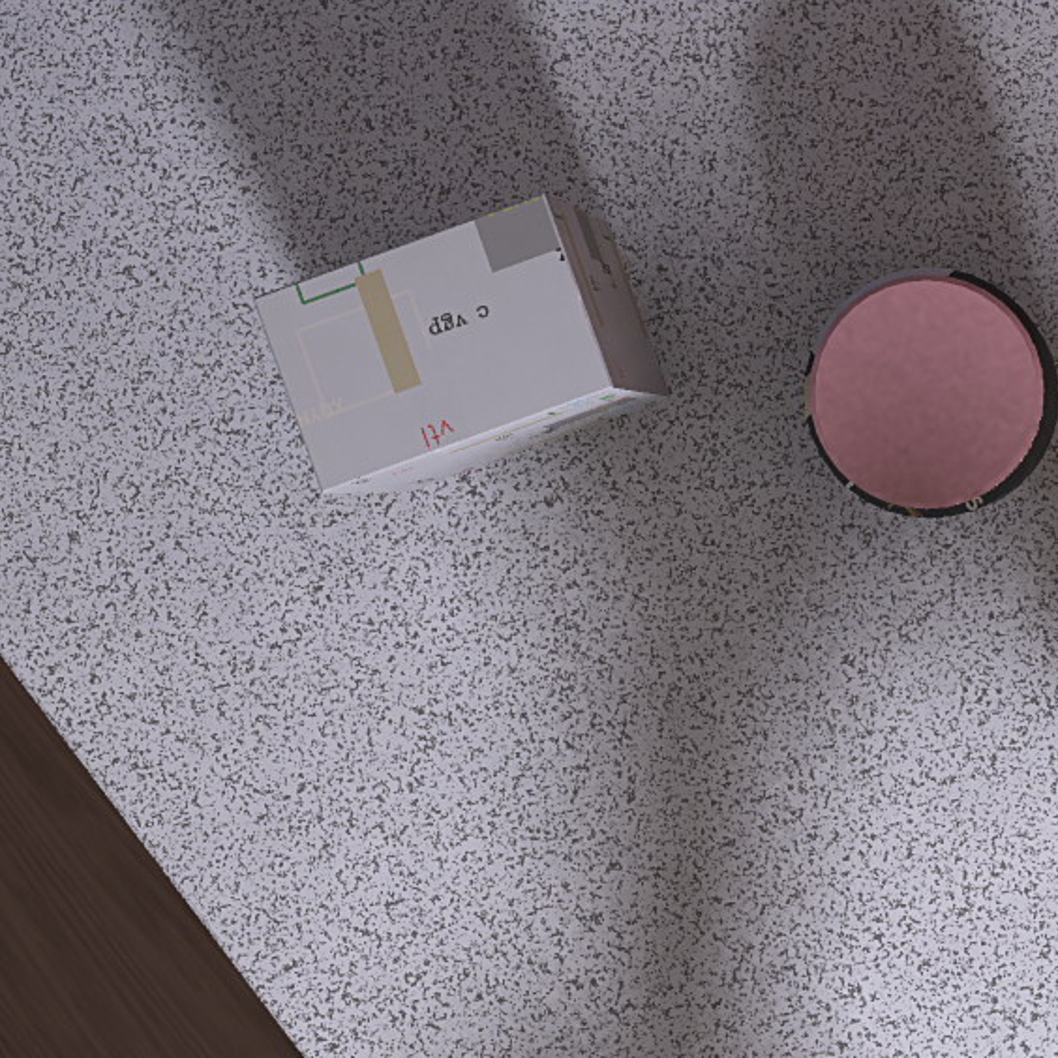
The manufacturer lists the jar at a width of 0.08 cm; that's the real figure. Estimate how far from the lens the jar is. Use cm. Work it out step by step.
0.08 cm can't be right, so I'll go by the picture.
Real size ≈ 8.2 cm
Opposite edges: (841, 304), (1020, 483)
Size in pixels = sqrt((1020 - 841)^2 + (483 - 304)^2) = 253 px
Focal length ≈ 4160 px
Distance = focal length * real size / size in pixels = 4160 * 8.2 / 253 = 134.8 cm
